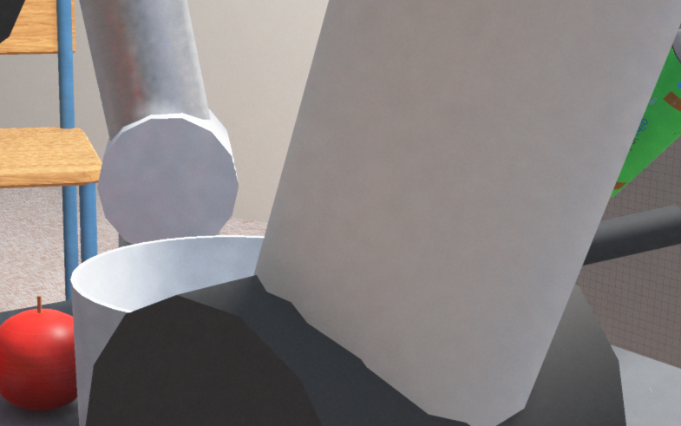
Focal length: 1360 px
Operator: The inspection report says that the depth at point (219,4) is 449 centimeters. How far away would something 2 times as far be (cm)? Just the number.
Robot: 898
